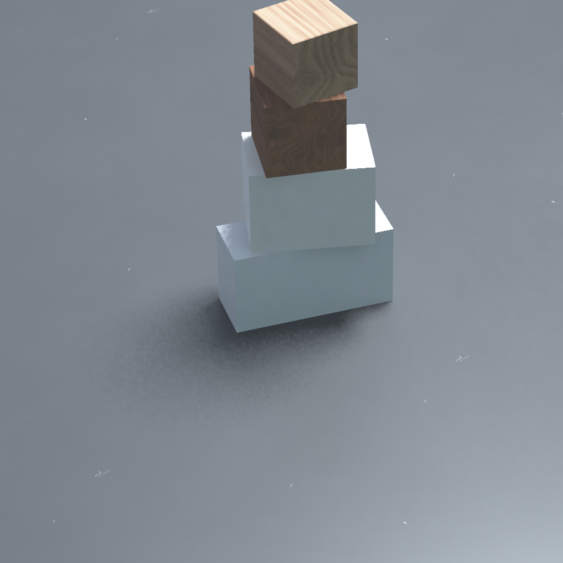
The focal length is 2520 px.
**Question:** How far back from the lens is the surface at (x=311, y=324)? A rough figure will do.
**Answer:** 1.4 m.

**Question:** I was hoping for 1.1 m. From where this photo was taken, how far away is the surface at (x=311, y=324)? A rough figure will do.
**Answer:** 1.4 m.

